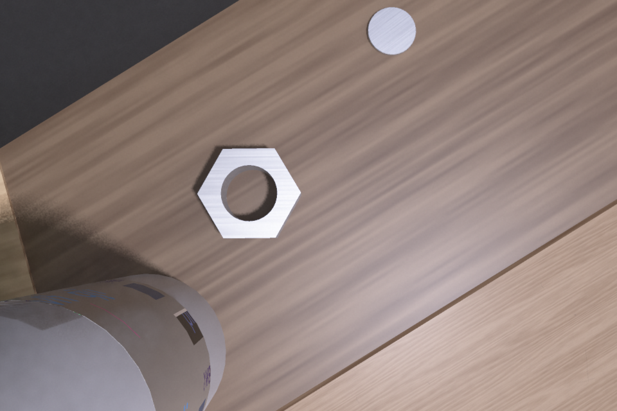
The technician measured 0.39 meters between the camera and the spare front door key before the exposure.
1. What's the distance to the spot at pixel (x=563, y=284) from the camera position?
About 0.858 meters.
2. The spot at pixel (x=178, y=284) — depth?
Approximately 0.25 meters.
